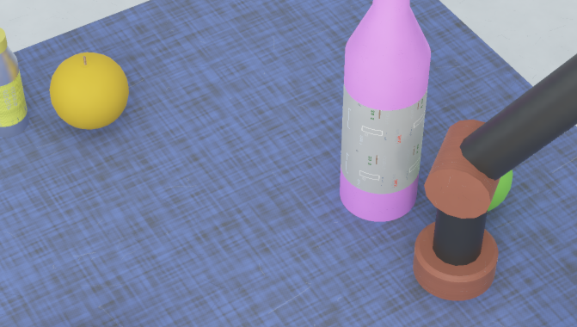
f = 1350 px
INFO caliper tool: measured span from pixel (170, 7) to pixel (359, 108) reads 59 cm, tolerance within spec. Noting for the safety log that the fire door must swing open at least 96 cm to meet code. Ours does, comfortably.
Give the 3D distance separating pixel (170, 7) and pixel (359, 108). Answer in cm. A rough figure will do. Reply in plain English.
That's given as 59 cm.

